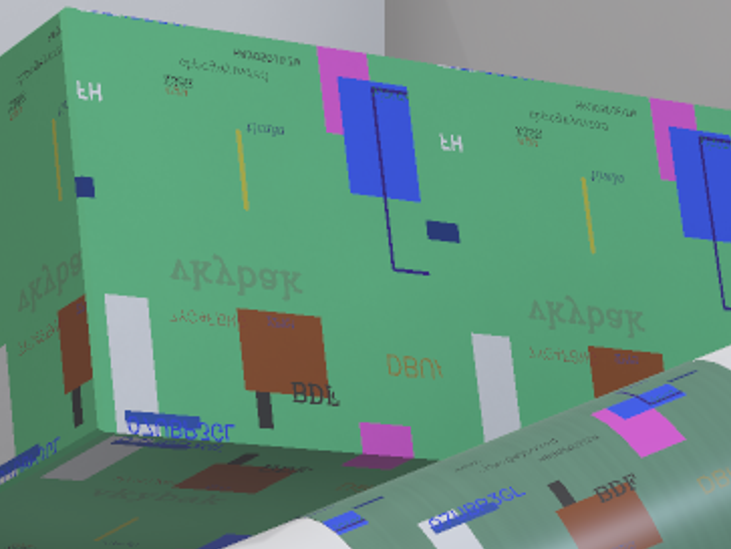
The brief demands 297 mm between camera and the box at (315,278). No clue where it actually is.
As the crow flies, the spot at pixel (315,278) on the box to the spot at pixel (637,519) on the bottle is 75 mm.
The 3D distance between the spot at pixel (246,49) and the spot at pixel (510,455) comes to 87 mm.
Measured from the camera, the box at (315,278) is 625 mm away.
